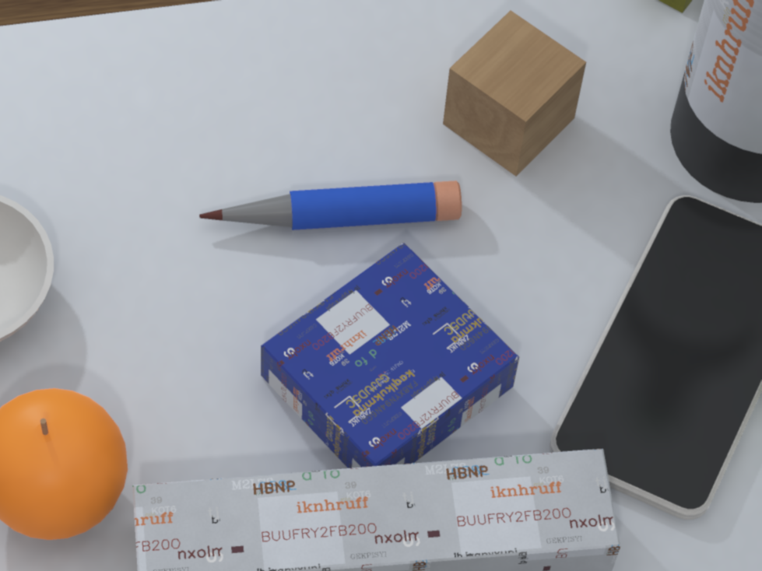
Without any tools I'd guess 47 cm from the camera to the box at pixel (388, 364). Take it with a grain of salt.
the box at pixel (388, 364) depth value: 93.5 cm
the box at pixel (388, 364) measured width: 8.7 cm
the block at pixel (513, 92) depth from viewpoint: 98.6 cm
